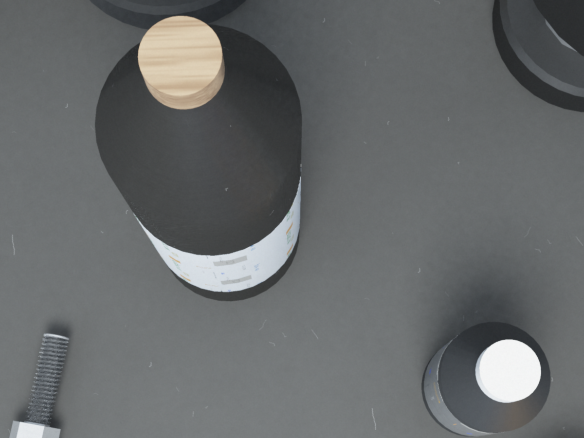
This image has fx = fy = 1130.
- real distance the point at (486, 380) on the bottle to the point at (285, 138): 17 centimeters
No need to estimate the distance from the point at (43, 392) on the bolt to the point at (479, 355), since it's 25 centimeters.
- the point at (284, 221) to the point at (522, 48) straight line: 22 centimeters
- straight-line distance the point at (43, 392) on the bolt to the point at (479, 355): 25 centimeters
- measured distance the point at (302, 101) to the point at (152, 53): 31 centimeters
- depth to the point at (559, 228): 67 centimeters
